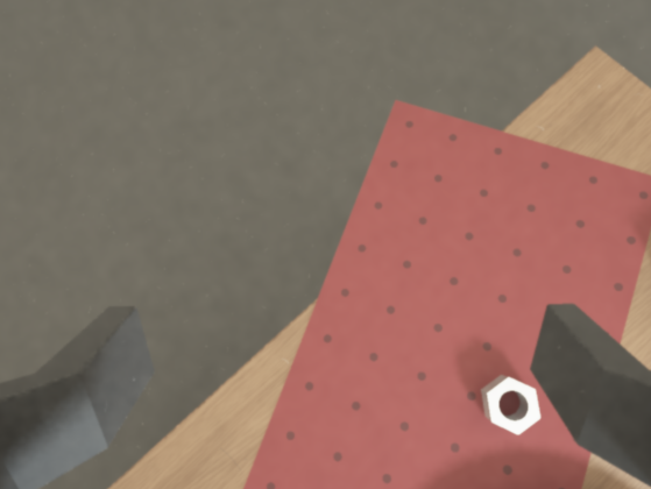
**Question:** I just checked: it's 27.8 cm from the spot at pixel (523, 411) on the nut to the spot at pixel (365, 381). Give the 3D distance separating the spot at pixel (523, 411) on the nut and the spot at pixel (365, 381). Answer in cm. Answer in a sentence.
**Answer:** The segment joining the spot at pixel (523, 411) on the nut and the spot at pixel (365, 381) has a length of 27.8 cm.

